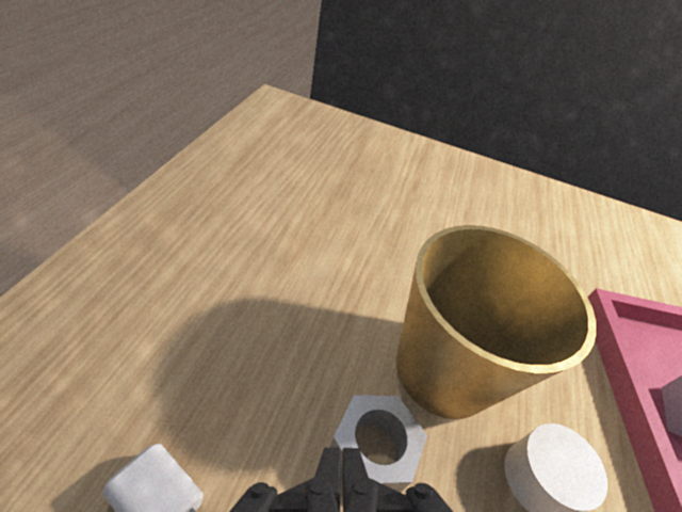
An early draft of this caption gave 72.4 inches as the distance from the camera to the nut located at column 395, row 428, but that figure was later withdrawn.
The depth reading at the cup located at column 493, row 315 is 9.2 inches.
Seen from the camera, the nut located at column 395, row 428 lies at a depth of 7.8 inches.
